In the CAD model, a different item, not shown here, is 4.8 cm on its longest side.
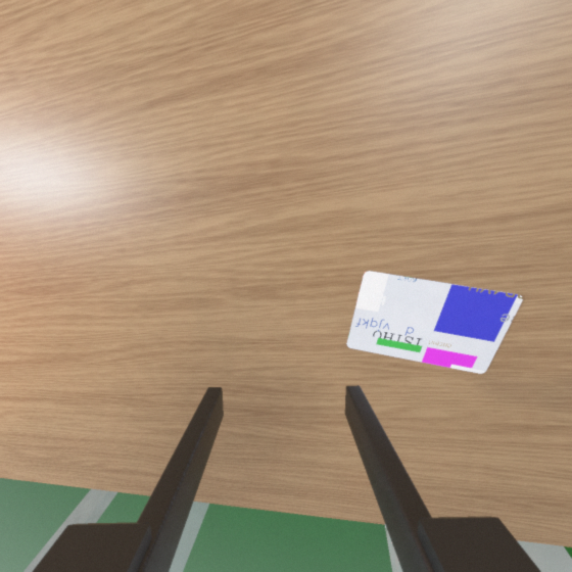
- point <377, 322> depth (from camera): 15.3 cm
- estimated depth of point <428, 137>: 11.7 cm
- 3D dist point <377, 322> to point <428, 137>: 10.1 cm
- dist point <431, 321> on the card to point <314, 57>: 15.2 cm
